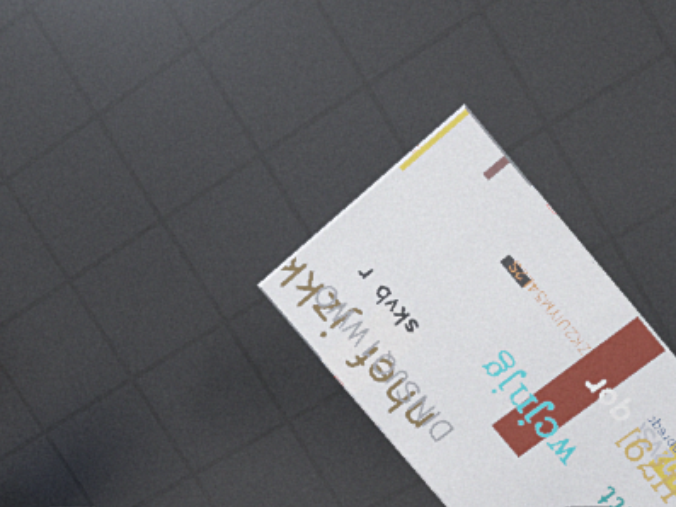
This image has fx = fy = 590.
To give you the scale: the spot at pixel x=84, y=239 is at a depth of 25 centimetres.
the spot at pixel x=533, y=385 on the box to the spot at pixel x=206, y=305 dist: 13.3 centimetres
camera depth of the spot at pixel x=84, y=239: 25 centimetres
